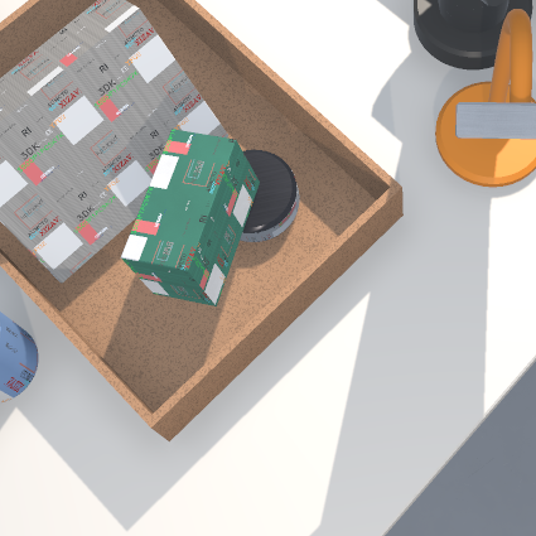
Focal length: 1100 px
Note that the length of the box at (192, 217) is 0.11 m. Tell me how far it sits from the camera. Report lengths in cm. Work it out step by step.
True size ≈ 11.0 cm (your figure)
Edges: (163, 295), (219, 137)
Size in the image = √((219 − 163)² + (295 − 137)²) = 168 px
Depth = focal length × true size ÷ size in the image = 1100 × 11.0 ÷ 168 = 72.0 cm
